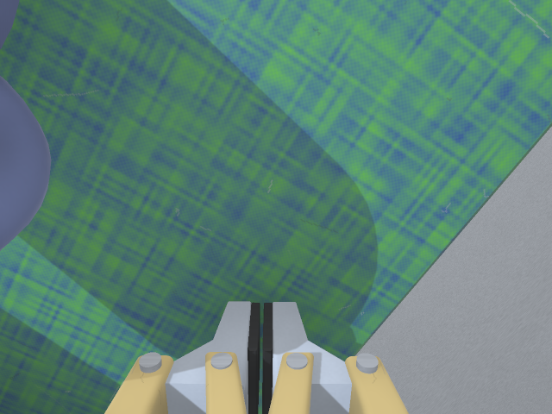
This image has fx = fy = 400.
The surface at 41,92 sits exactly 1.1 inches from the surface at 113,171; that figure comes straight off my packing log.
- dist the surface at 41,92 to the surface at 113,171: 1.1 inches.
